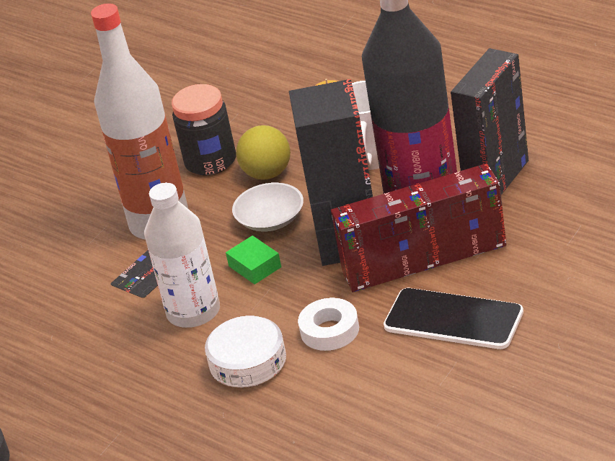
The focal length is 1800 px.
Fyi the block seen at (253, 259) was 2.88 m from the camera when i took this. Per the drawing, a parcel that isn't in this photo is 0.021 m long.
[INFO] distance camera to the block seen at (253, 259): 2.88 m
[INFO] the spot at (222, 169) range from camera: 3.12 m
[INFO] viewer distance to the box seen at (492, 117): 2.86 m
